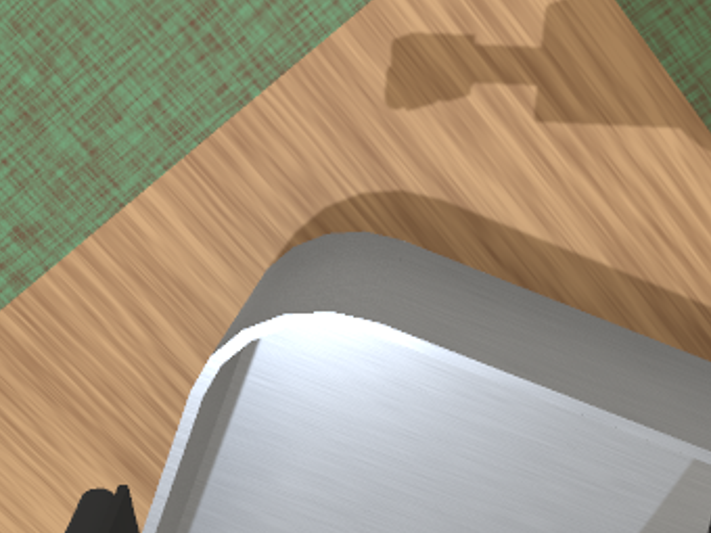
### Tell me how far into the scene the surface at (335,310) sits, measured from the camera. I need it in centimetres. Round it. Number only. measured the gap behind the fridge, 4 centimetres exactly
22

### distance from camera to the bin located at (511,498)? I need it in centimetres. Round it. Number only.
31

